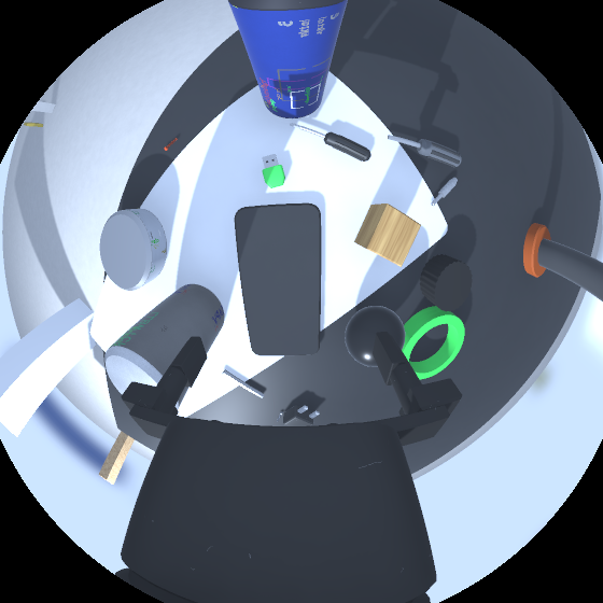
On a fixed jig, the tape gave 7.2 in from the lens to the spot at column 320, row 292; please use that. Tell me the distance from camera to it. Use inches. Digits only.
7.2
